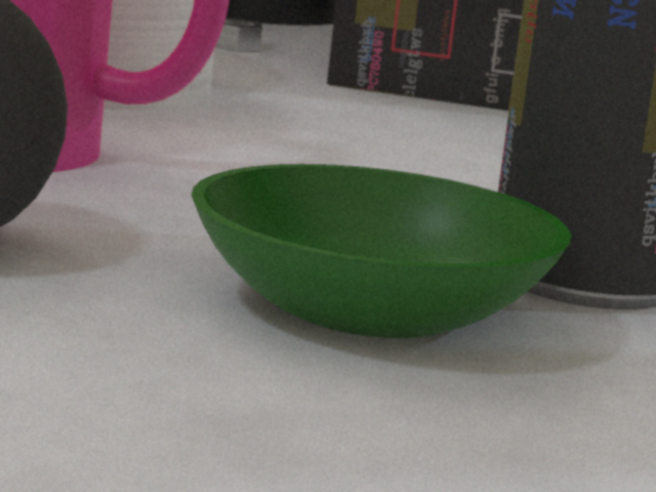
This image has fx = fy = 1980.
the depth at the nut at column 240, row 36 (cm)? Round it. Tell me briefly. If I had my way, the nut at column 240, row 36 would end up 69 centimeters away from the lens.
Looks like 80 centimeters.
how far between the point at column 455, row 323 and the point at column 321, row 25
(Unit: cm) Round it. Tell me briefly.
That's roughly 46 centimeters.
